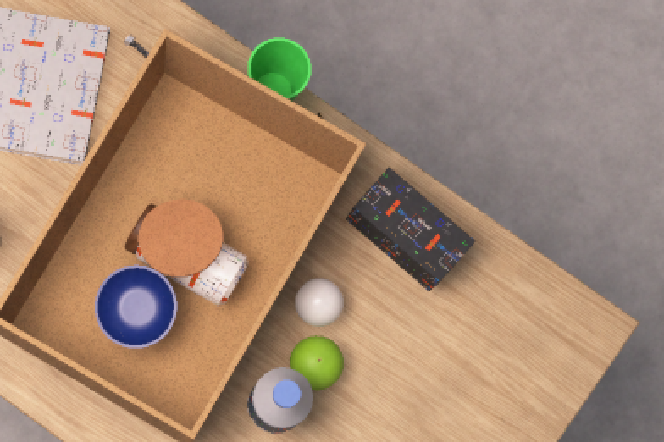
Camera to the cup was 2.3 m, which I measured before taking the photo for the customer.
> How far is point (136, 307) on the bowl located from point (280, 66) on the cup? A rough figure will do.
approximately 0.3 m
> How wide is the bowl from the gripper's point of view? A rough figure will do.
approximately 0.1 m
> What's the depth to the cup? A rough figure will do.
2.3 m
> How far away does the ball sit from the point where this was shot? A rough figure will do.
approximately 2.2 m
